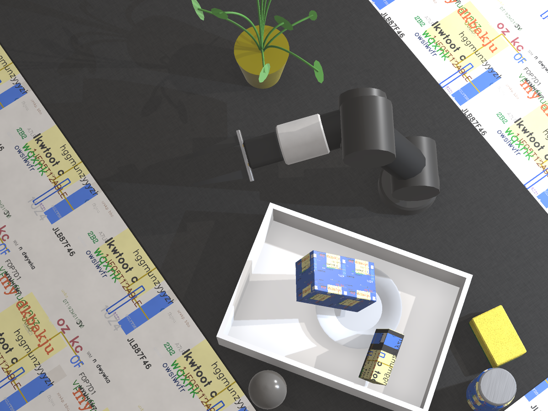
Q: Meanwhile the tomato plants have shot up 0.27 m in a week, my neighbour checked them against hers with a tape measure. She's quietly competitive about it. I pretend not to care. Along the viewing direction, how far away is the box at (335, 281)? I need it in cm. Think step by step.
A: Real size ≈ 13.9 cm
Endpoints: (296, 274), (374, 288)
Size in pixels = √((374 − 296)² + (288 − 274)²) = 79 px
Focal length ≈ 1030 px
Depth = focal length × real size / size in pixels = 1030 × 13.9 / 79 = 181.2 cm
